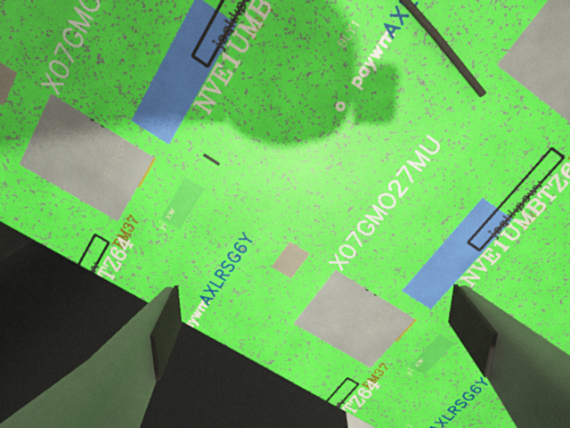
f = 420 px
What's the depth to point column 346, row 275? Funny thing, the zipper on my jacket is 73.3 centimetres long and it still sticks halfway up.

The depth is 34.8 centimetres.

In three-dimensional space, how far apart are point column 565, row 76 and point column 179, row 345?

Looks like 63.9 centimetres.

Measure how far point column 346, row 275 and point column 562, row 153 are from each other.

Looks like 18.6 centimetres.

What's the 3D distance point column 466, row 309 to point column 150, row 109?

They're about 26.4 centimetres apart.

